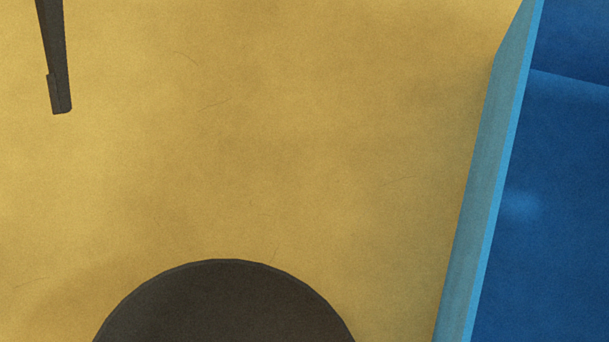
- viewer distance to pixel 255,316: 107.9 cm
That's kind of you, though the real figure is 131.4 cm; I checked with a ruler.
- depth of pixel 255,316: 131.4 cm
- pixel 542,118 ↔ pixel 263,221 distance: 25.4 cm
